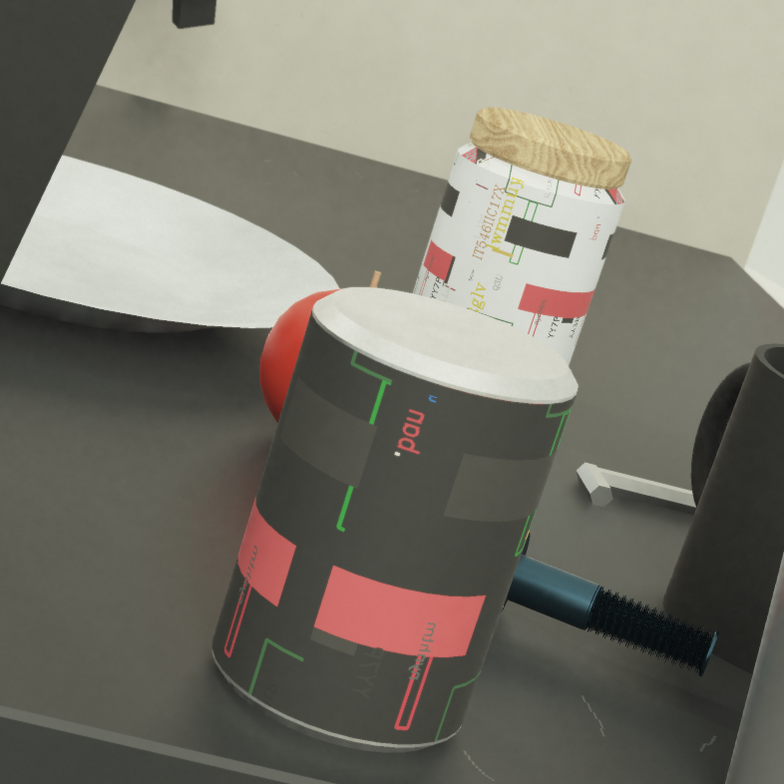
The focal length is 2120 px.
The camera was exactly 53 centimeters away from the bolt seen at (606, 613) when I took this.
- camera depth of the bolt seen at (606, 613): 53 centimeters.
